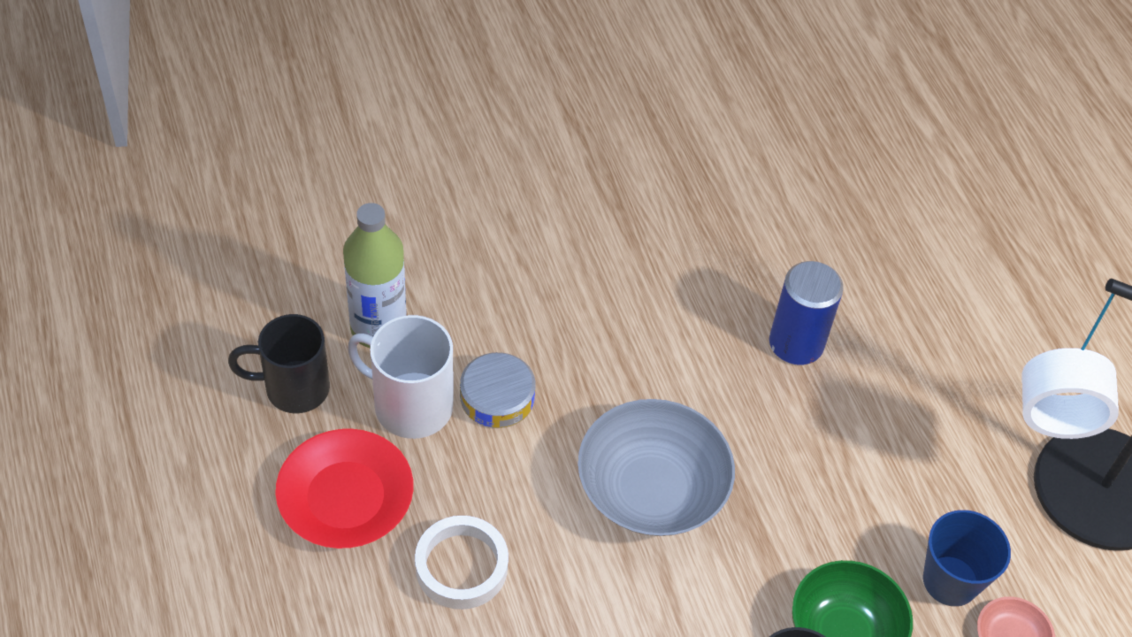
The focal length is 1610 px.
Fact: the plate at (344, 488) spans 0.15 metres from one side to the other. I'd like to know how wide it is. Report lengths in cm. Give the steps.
True size ≈ 15.0 cm (from the question)
No estimate is needed, so the answer is 15.0 cm.
